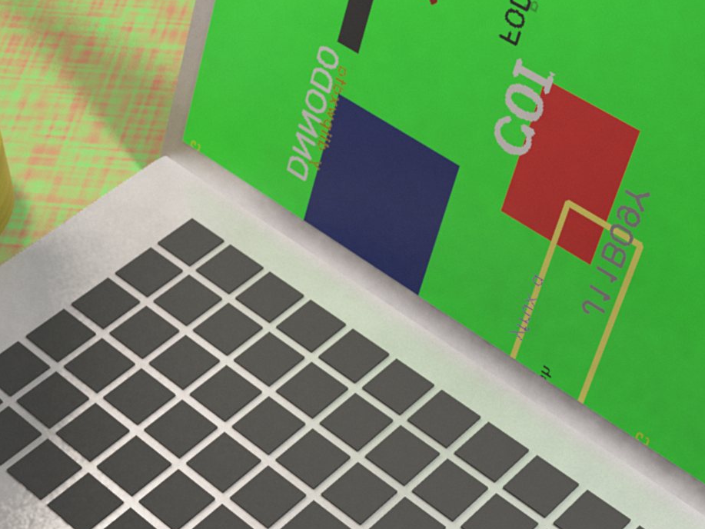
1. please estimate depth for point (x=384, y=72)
about 53.3 cm
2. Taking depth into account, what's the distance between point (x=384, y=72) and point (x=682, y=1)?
about 10.8 cm
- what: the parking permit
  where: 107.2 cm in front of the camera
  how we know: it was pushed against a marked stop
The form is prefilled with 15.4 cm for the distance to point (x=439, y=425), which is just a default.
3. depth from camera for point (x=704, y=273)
about 47.4 cm
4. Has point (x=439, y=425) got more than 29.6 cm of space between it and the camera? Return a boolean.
true
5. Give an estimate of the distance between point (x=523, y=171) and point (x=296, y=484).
about 11.5 cm
